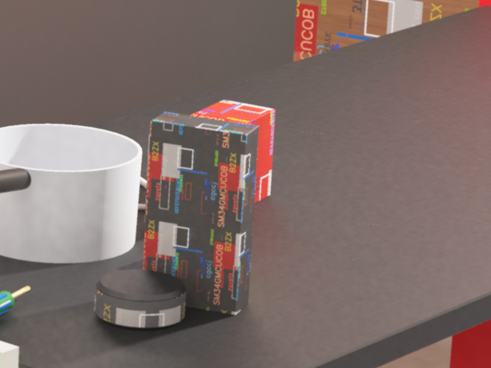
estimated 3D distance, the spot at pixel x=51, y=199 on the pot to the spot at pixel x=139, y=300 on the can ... 0.22 meters.
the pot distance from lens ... 3.31 meters.
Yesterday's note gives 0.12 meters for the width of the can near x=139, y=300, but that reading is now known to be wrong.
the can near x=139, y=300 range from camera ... 3.13 meters.
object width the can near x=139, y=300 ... 0.08 meters.
